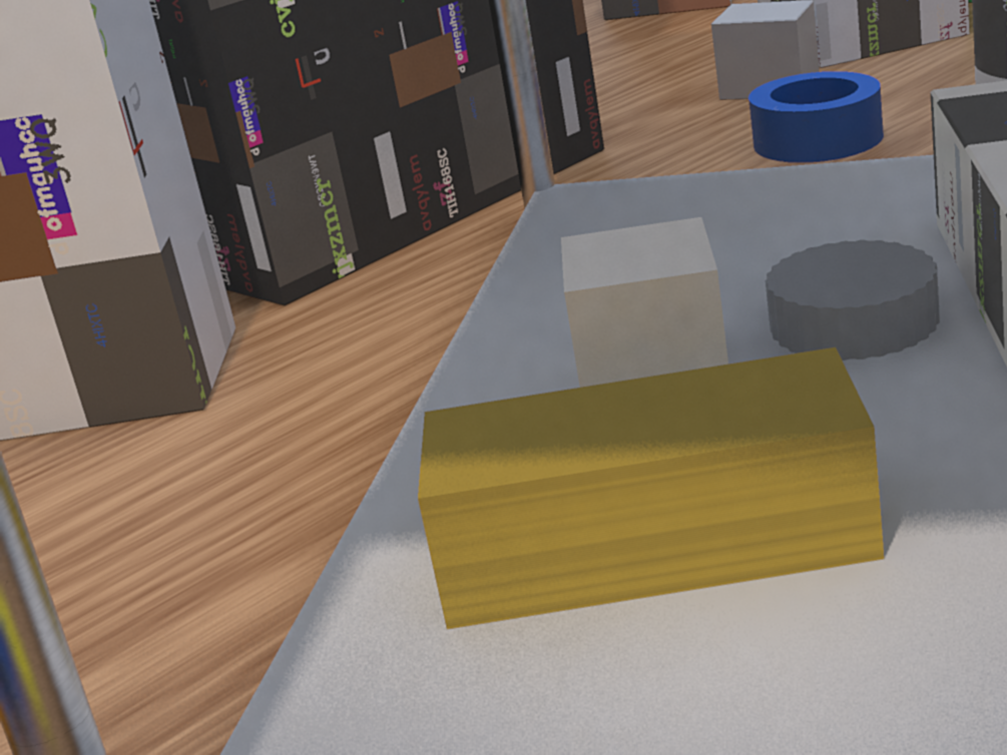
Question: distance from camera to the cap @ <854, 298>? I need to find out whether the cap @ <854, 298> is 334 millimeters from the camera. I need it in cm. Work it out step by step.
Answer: Physical size ≈ 4.1 cm
Edges: (767, 305), (937, 295)
Size in the image = √((937 - 767)² + (305 - 295)²) = 170 px
Focal length ≈ 1560 px
Depth = focal length · physical size / size in the image = 1560 · 4.1 / 170 = 37.6 cm
